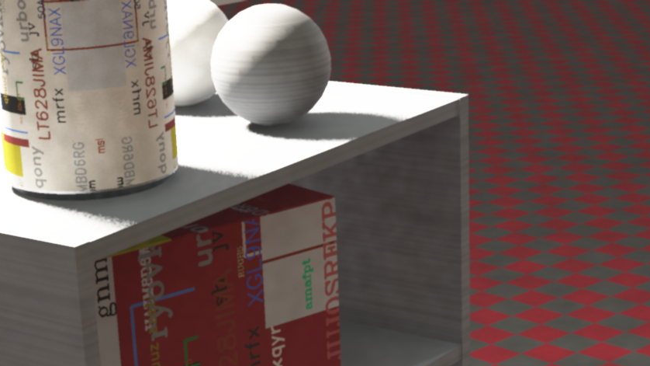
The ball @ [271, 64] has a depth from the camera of 719 mm.
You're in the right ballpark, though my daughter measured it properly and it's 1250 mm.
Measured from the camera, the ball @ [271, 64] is 1250 mm away.
